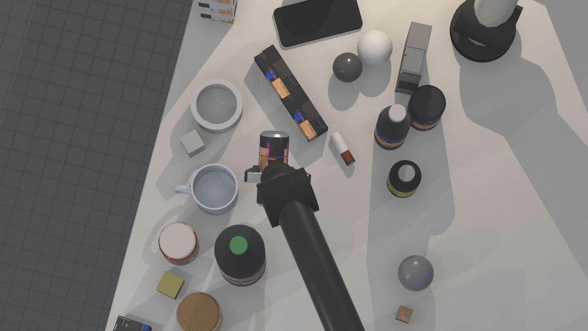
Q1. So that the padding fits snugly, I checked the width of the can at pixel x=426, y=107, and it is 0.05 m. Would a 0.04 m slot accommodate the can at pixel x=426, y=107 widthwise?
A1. no

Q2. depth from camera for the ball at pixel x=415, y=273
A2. 2.65 m.

